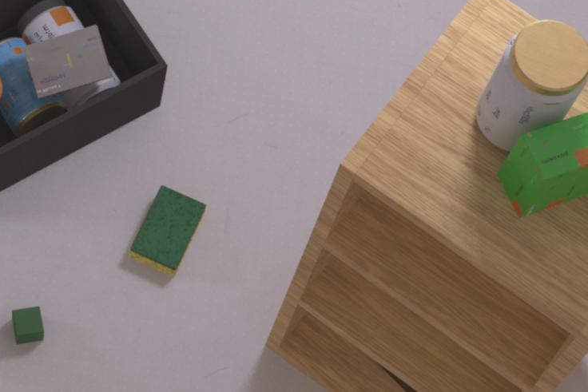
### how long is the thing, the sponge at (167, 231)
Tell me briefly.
That's around 0.1 metres.

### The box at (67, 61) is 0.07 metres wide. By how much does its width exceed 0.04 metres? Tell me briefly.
Going by the figure you gave, it's 0.03 metres.

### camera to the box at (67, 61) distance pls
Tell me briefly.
2.57 metres.

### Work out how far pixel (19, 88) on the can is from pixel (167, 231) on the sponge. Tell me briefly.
0.27 metres

